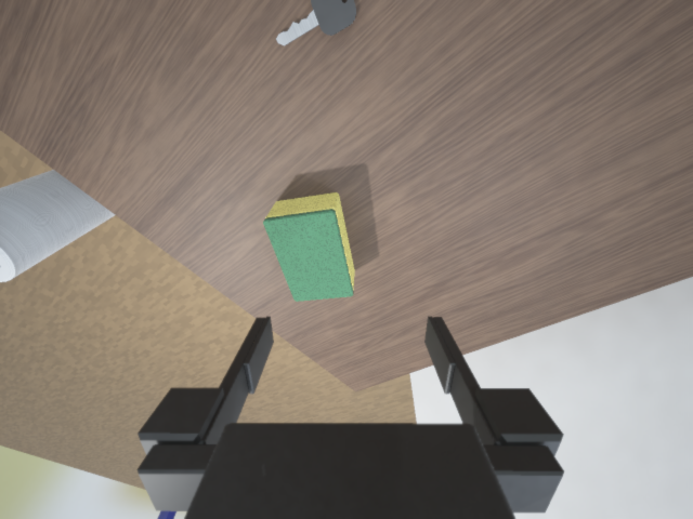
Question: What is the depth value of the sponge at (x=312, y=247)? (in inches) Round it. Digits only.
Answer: 10

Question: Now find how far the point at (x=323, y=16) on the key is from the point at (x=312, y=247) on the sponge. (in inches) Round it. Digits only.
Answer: 6

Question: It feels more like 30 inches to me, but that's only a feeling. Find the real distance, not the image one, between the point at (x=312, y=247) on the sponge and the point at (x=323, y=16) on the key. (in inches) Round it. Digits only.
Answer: 6

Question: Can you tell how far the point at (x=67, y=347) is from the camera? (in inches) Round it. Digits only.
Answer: 62

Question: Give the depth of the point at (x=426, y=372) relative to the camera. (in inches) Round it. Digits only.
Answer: 27

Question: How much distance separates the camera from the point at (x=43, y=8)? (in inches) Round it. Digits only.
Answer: 7

